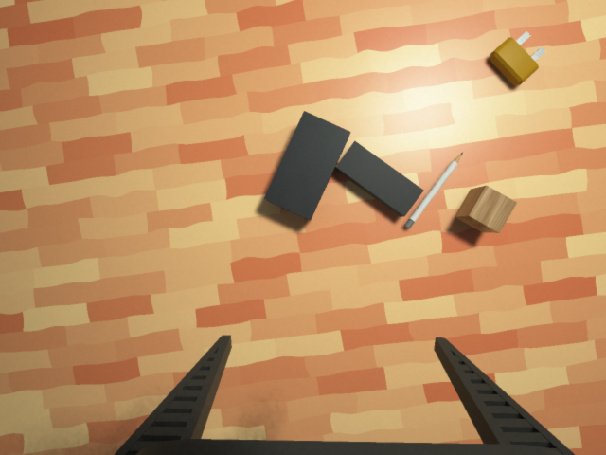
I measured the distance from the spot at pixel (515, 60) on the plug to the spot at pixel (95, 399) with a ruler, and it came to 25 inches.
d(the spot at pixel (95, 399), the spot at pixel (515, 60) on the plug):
25 inches
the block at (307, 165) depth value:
14.7 inches
